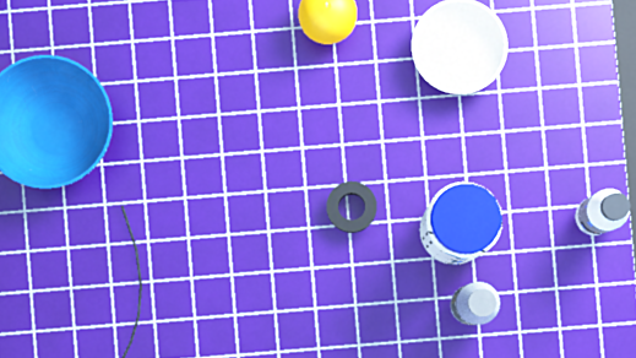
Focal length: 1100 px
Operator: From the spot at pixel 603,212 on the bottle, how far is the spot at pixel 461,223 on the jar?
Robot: It's about 16 cm.
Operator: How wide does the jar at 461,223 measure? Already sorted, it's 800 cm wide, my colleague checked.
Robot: Roughly 8 cm. The 800 cm figure must have the wrong number or unit.
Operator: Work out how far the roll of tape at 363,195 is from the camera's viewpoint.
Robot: It's about 129 cm away.
